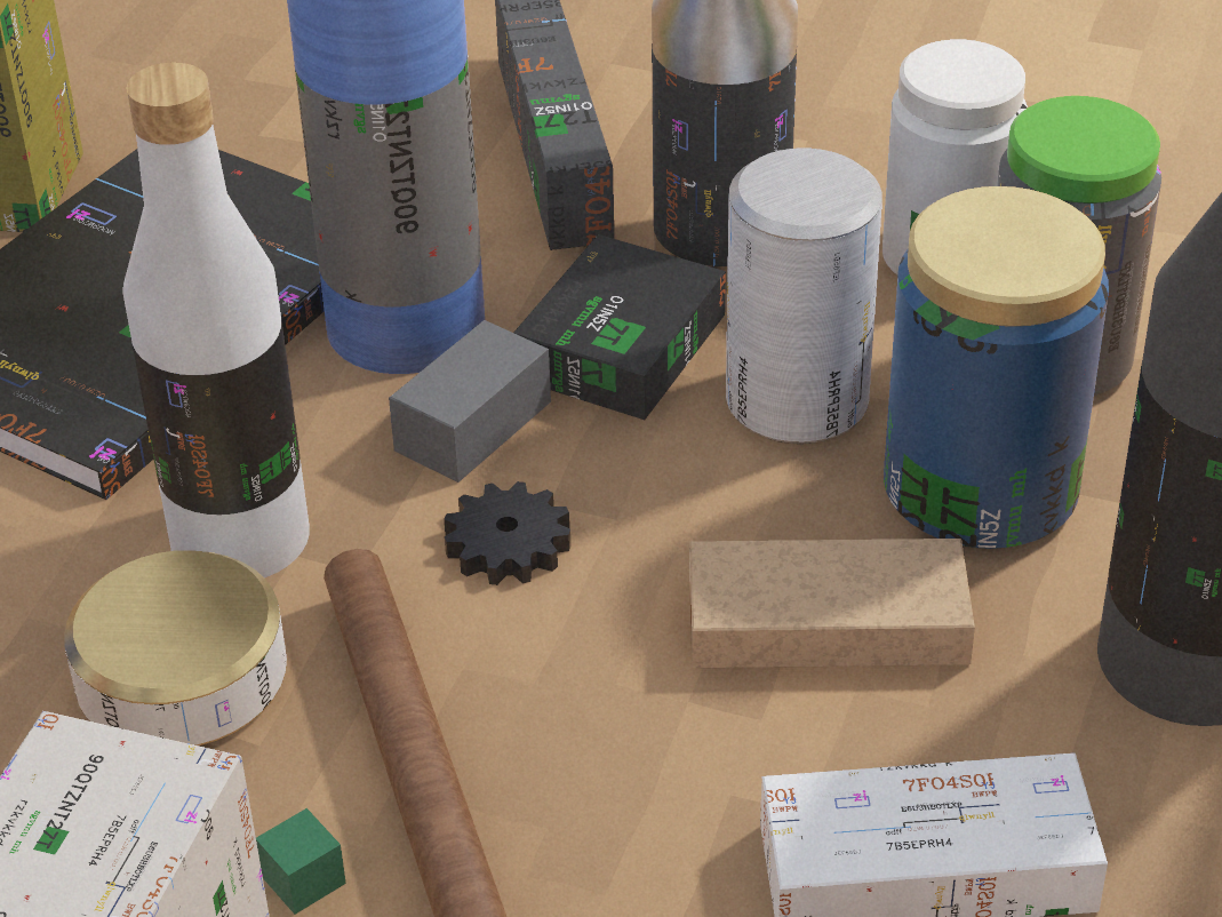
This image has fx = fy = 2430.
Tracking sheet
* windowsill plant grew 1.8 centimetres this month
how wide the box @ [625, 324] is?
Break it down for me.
Depth ~ 114.1 cm
Endpoints: (563, 274), (685, 366)
Size in the image = sqrt((685 - 563)**2 + (366 - 274)**2) = 153 px
Physical size = depth * size in the image / focal length = 114.1 * 153 / 2430 = 7.2 cm
